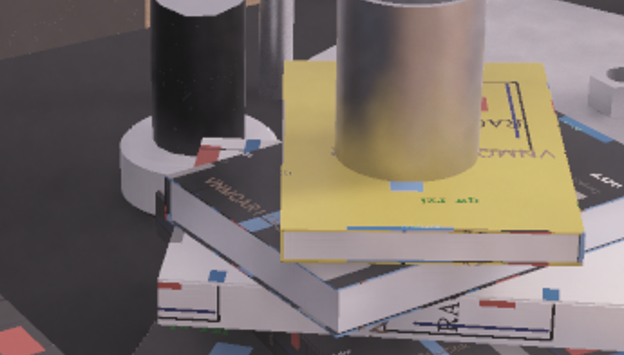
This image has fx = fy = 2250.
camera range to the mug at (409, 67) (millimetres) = 990
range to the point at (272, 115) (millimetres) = 1416
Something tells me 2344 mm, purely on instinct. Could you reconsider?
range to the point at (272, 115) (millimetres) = 1416
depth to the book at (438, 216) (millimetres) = 982
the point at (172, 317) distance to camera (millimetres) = 1018
